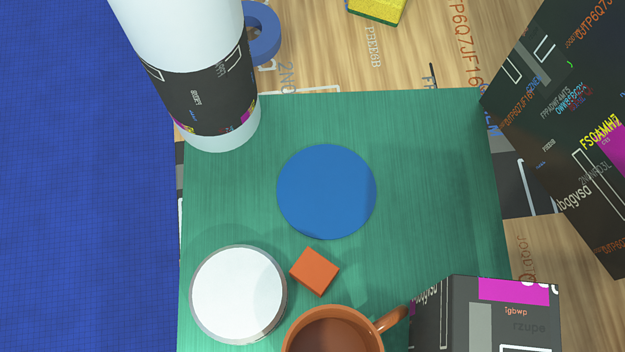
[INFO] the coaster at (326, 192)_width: 10 cm.
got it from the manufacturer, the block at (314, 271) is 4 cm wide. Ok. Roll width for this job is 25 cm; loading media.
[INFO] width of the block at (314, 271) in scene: 4 cm.
